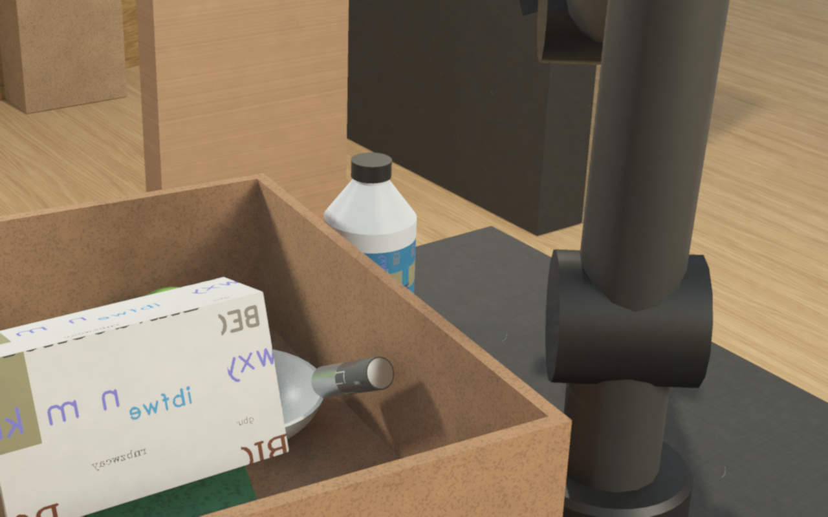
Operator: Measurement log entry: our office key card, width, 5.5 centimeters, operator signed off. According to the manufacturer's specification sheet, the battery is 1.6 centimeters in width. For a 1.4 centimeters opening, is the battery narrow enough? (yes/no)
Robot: No.
